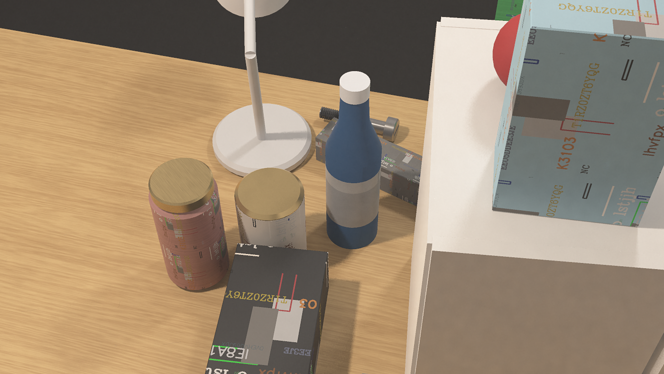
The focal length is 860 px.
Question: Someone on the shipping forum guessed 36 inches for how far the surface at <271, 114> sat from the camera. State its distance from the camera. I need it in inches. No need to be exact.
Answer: ~44 inches

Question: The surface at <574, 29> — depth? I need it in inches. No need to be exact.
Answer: ~19 inches

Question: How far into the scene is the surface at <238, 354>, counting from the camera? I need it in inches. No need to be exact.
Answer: ~32 inches

